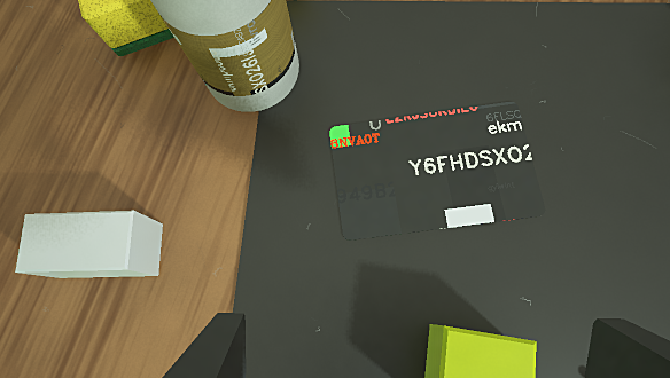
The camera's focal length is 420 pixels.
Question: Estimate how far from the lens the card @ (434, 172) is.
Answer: 7.3 in

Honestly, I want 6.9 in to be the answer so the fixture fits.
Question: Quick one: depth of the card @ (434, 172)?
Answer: 7.3 in

